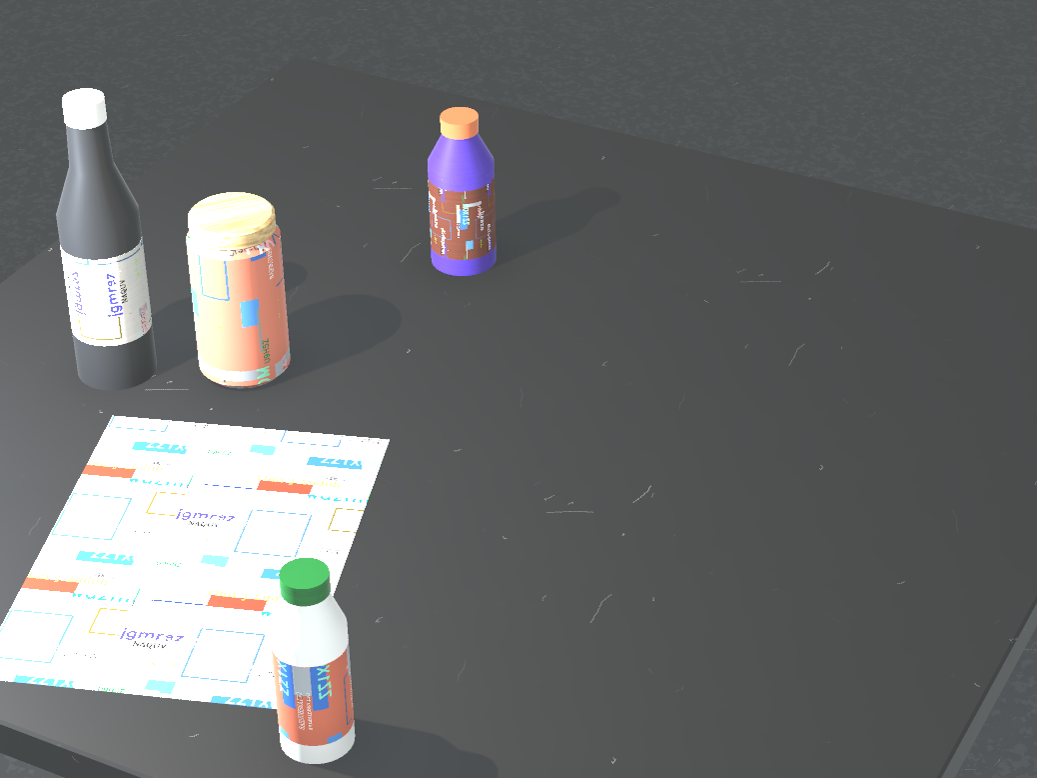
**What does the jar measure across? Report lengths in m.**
0.07 meters

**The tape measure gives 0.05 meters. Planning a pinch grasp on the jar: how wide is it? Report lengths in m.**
0.05 meters

